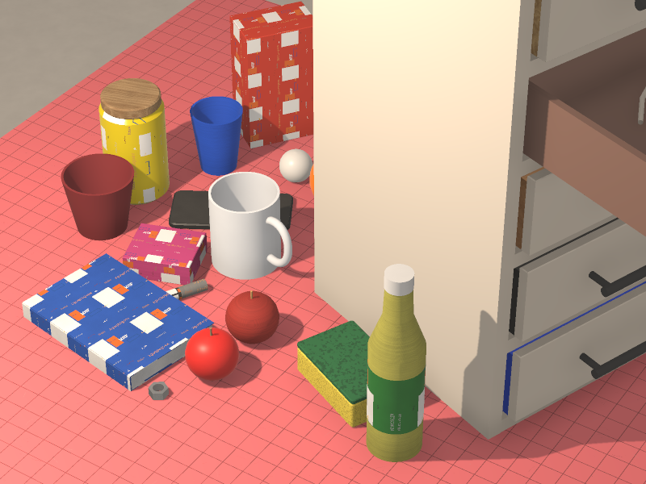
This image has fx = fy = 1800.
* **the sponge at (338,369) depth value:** 196 centimetres
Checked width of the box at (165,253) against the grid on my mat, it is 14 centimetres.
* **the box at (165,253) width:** 14 centimetres
